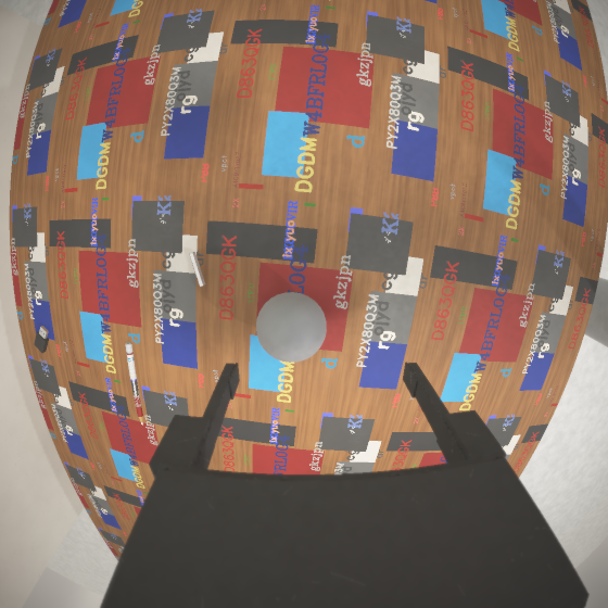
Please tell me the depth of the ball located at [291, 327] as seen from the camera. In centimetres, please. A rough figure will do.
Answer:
22 centimetres.
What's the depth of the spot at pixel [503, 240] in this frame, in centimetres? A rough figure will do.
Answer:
25 centimetres.
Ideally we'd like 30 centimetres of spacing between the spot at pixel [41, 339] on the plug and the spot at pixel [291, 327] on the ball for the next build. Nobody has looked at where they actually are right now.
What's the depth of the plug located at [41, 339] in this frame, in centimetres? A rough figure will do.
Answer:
29 centimetres.
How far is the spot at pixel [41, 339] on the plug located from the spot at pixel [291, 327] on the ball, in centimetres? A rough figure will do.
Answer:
32 centimetres.
